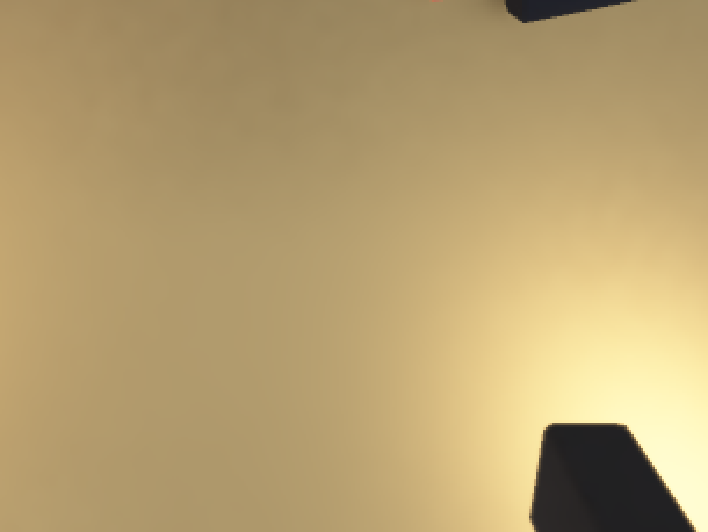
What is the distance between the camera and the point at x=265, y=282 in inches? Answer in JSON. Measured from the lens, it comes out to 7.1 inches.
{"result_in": 7.1}
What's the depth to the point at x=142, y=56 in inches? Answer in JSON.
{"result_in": 6.1}
